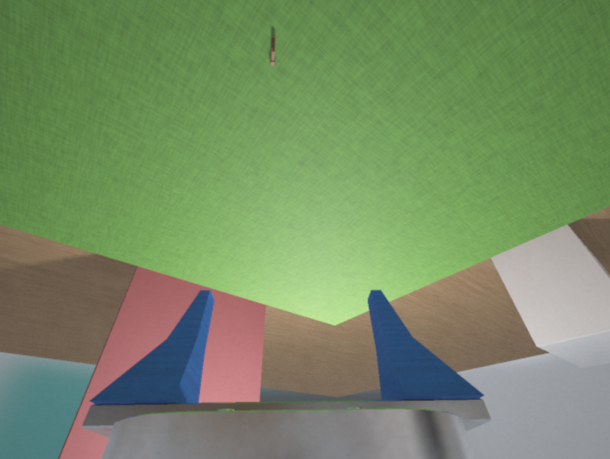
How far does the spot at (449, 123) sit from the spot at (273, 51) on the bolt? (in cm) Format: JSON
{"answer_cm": 24.4}

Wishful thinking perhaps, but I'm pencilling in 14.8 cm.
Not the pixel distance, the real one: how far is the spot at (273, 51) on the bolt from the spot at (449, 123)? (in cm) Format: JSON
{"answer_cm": 24.4}

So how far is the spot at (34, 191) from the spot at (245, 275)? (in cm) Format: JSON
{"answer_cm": 41}

